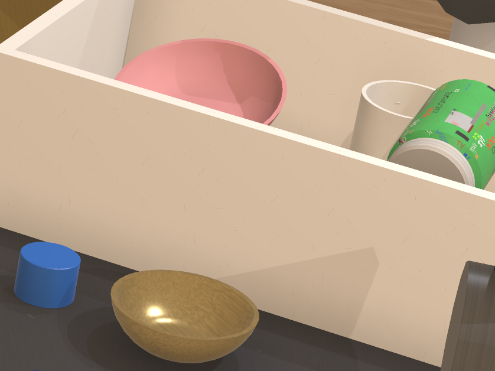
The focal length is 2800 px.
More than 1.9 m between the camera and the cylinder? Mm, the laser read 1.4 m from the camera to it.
Nope.
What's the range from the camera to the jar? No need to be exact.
~1.4 m.
